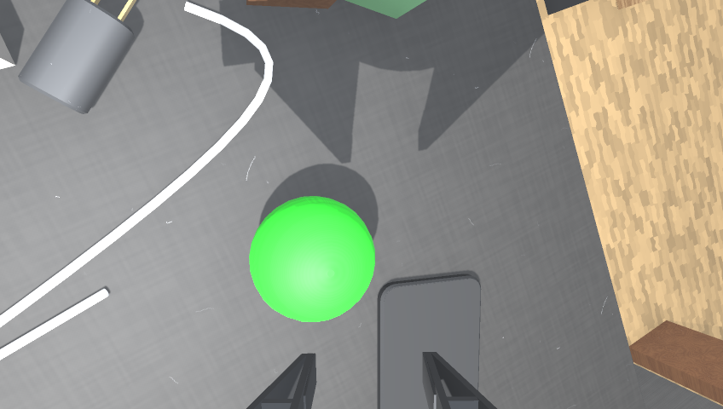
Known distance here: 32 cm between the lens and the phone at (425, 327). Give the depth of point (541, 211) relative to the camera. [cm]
35.4 cm.
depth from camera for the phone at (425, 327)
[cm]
32 cm.
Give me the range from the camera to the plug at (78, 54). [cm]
21.7 cm.
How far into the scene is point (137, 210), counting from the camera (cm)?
25.8 cm.
